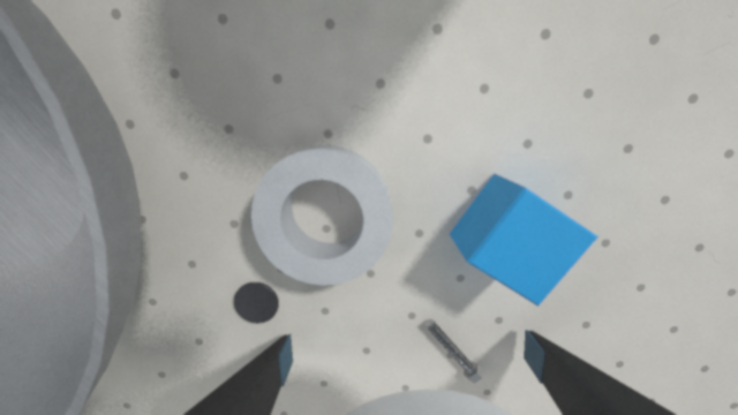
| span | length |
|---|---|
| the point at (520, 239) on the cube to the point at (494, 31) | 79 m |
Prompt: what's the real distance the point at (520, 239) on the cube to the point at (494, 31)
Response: I think there's been a mix-up: it looks like 79 mm, not 79 m.

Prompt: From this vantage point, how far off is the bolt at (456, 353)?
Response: 158 mm

